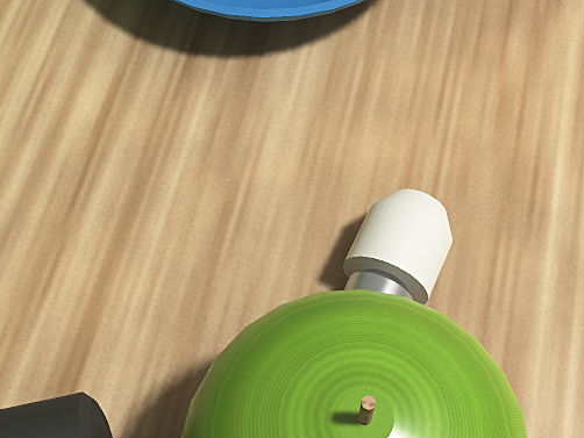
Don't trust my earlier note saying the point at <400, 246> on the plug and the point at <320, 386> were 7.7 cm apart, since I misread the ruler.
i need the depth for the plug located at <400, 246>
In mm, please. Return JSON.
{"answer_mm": 240}
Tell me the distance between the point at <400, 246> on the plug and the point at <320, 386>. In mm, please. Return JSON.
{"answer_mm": 71}
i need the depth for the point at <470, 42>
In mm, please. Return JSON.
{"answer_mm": 300}
